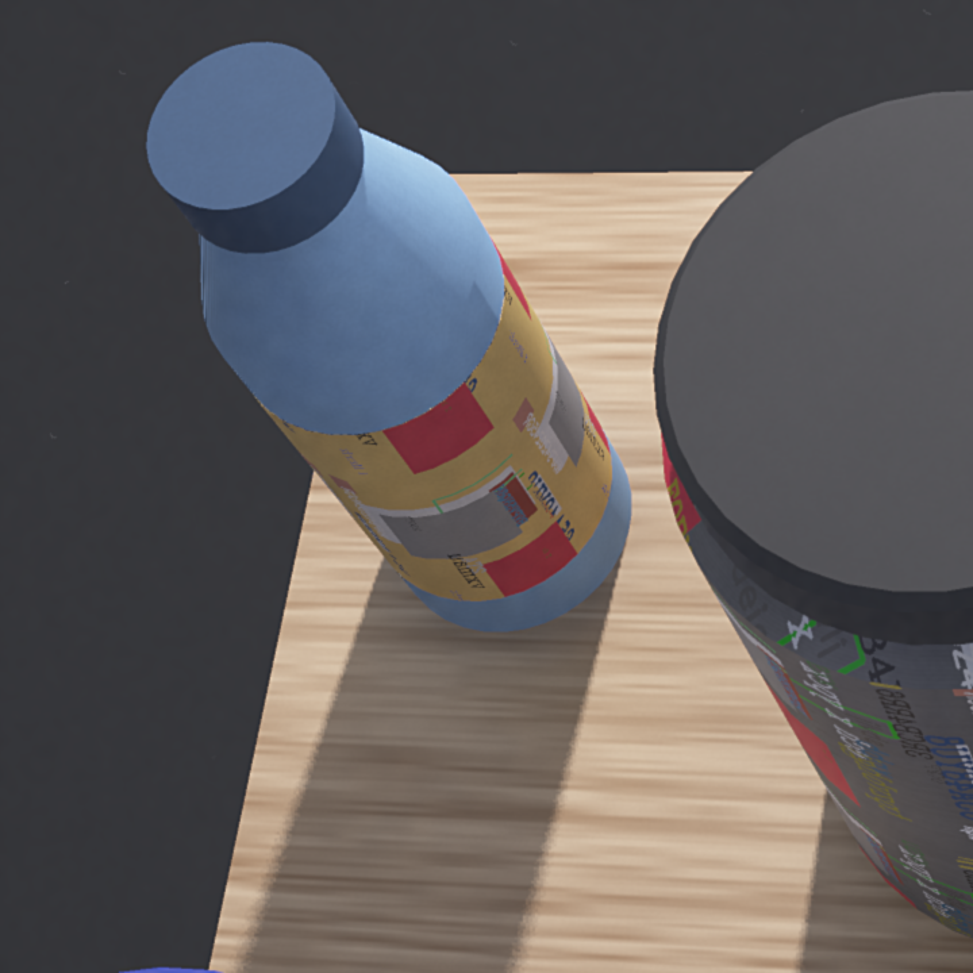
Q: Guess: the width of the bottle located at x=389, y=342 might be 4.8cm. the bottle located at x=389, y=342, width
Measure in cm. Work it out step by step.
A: Depth ≈ 46.2 cm
Endpoints: (275, 421), (496, 247)
Size in pixels = √((496 - 275)² + (421 - 247)²) = 281 px
Focal length ≈ 2790 px
Real size = depth · size in pixels / focal length = 46.2 · 281 / 2790 = 4.7 cm
